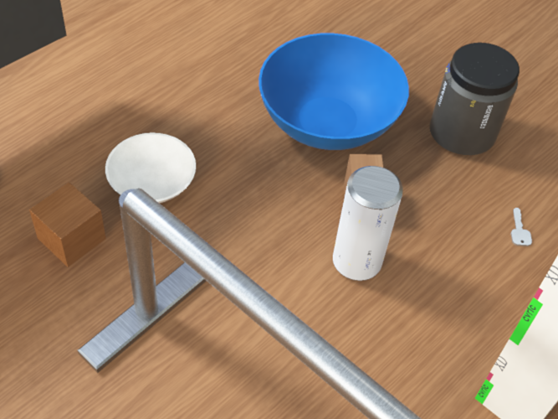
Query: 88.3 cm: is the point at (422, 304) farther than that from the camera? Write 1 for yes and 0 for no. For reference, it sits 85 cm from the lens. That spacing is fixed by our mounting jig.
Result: 0
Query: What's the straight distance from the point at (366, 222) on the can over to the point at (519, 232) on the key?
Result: about 21.6 cm
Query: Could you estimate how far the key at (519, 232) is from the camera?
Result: about 90.9 cm
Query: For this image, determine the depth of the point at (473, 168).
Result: about 96.3 cm
